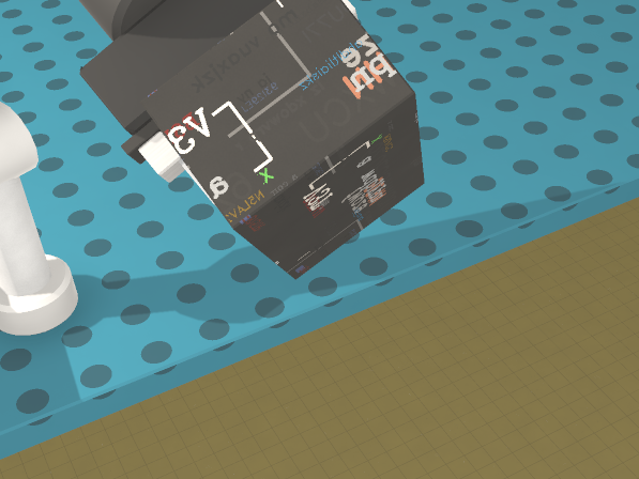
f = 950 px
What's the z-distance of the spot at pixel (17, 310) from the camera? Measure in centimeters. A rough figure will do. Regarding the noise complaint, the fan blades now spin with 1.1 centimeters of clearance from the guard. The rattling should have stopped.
80 centimeters
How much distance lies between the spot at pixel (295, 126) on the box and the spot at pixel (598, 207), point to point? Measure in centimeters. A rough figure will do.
65 centimeters
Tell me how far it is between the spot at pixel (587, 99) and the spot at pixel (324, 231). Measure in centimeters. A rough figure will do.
69 centimeters
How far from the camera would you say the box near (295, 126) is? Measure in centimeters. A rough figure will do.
37 centimeters
